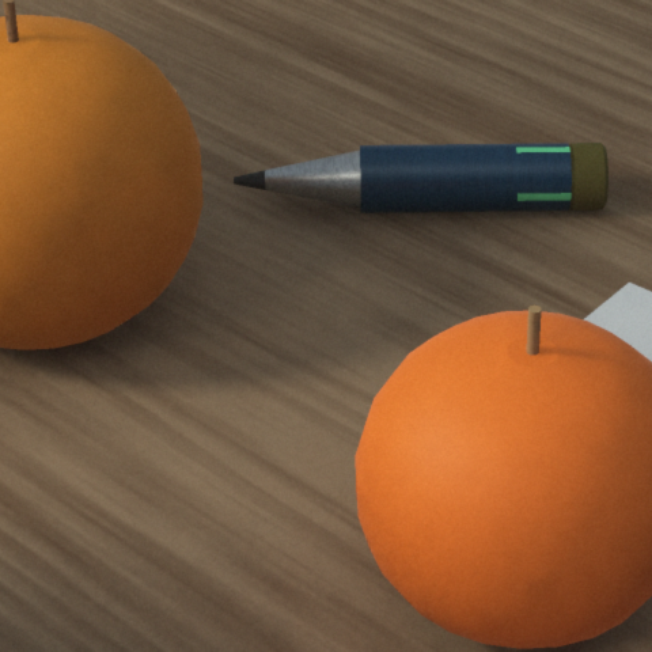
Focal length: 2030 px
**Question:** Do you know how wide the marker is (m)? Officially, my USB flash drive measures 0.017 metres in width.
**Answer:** 0.018 metres

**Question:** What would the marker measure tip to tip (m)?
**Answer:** 0.1 metres

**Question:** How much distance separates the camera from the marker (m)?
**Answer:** 0.541 metres

